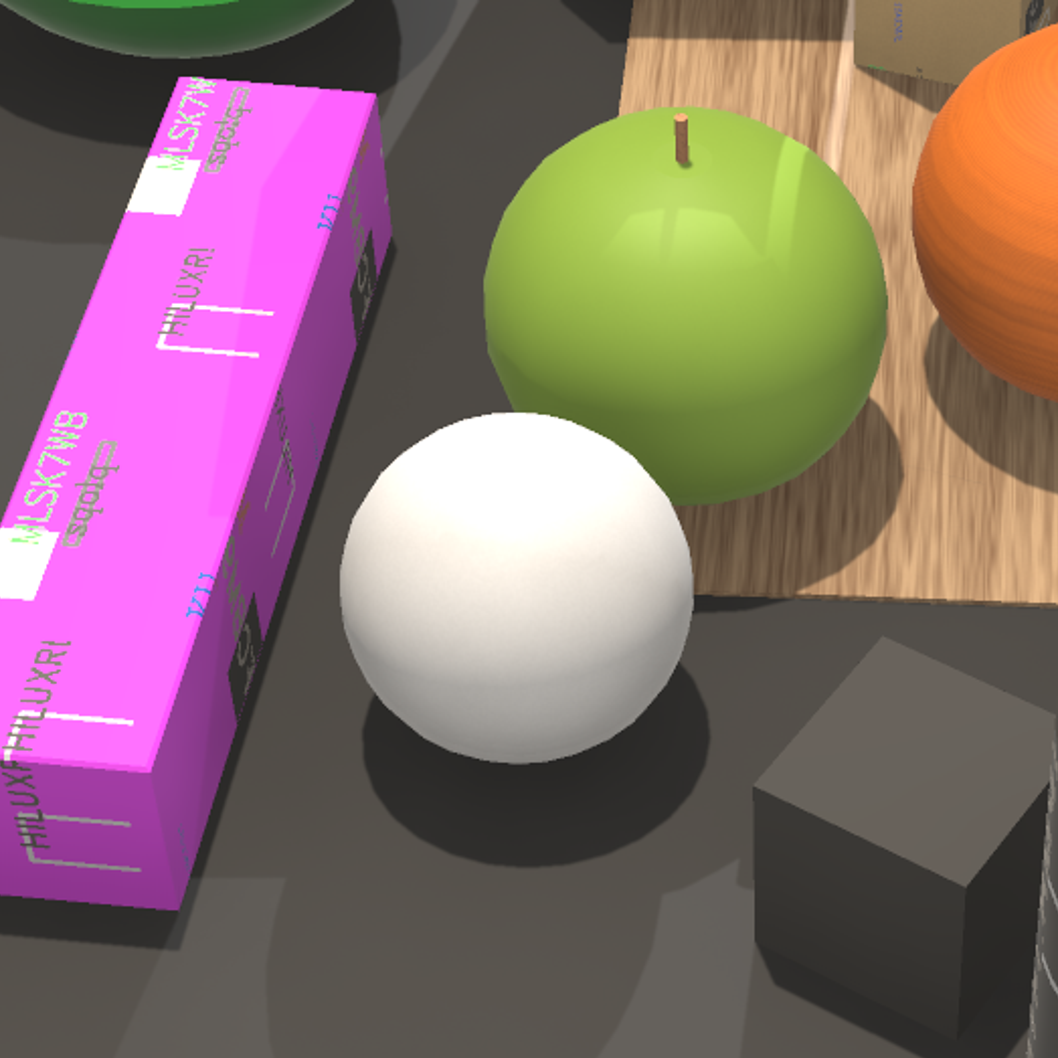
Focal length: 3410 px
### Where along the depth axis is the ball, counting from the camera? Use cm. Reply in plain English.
Its depth is about 61.7cm.

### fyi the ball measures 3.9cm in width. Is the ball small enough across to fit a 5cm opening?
yes

